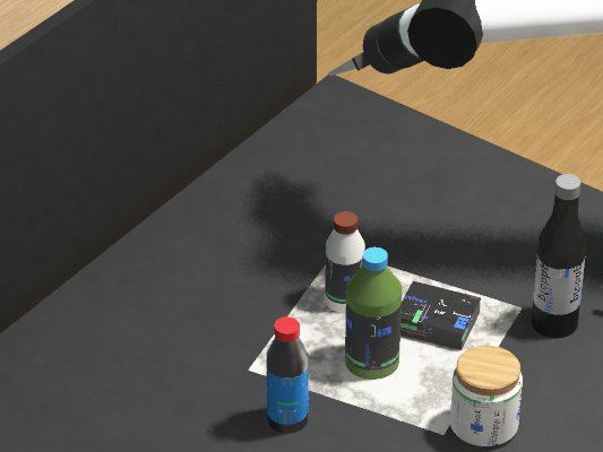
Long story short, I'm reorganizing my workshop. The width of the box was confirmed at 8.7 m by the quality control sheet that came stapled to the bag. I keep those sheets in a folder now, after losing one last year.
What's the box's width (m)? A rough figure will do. It looks closer to 0.1 m, so I'd double-check that 8.7 m.
